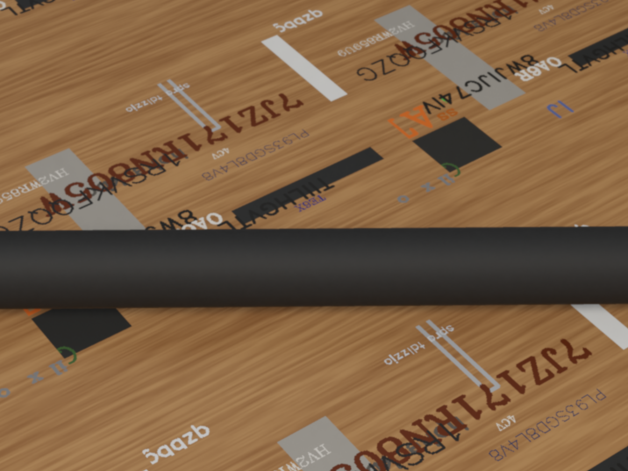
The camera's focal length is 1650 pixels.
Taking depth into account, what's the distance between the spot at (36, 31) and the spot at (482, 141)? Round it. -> 0.18 metres
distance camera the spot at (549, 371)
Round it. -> 0.51 metres
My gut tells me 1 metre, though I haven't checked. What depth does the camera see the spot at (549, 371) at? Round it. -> 0.51 metres
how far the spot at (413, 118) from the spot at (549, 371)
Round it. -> 0.13 metres
